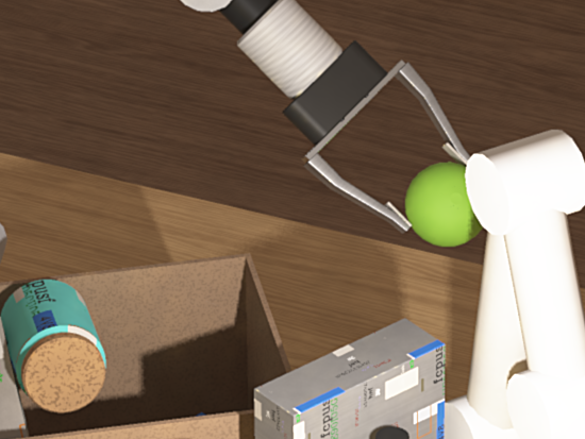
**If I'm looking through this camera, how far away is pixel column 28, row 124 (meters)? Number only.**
6.92

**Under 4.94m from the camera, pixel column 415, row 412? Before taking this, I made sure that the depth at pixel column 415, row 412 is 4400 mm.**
Yes

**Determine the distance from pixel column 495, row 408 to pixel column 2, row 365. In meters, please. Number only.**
0.46

